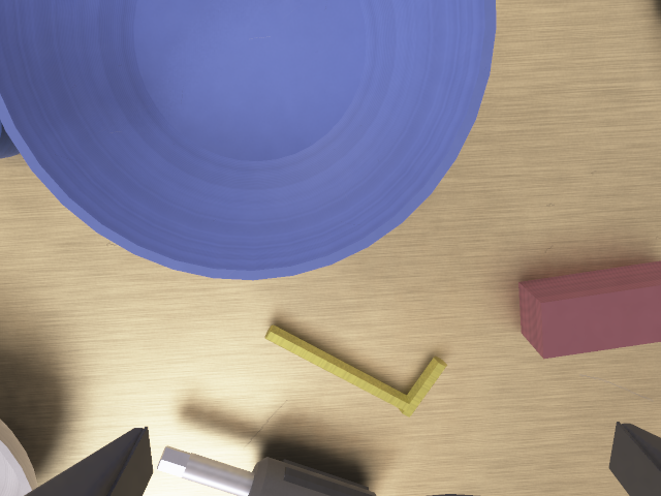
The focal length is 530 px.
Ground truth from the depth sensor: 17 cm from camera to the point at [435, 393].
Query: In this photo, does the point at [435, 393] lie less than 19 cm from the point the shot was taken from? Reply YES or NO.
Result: YES
